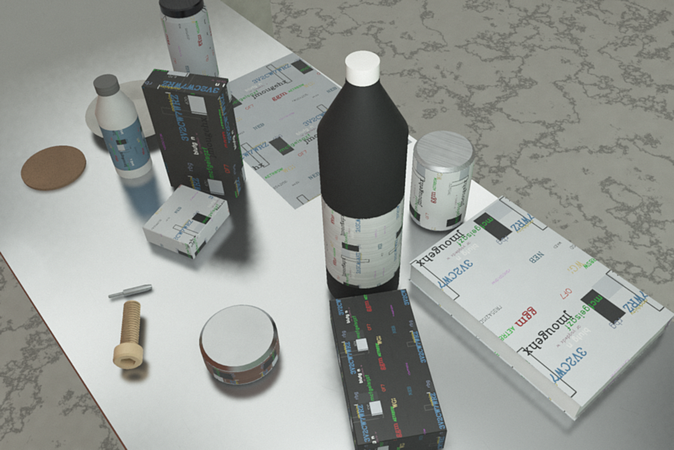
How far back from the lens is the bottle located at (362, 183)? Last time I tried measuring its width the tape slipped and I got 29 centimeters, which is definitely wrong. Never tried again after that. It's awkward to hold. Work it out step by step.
Physical size ~ 8.5 cm
Opposite edges: (319, 177), (406, 171)
Size in the image = sqrt((406 - 319)**2 + (177 - 171)**2) = 87 px
Focal length ~ 680 px
Depth = focal length * physical size / size in the image = 680 * 8.5 / 87 = 66.4 cm
